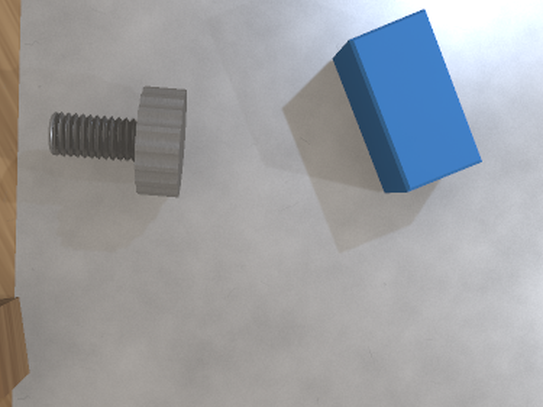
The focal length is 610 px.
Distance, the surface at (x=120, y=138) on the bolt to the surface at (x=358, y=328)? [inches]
Taking depth into account, the surface at (x=120, y=138) on the bolt and the surface at (x=358, y=328) are 6 inches apart.

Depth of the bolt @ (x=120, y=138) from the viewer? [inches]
The range from the camera to the bolt @ (x=120, y=138) is 10 inches.

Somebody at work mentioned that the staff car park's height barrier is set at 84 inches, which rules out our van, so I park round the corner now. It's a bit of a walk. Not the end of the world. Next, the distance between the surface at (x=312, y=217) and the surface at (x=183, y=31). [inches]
The distance from the surface at (x=312, y=217) to the surface at (x=183, y=31) is 4 inches.

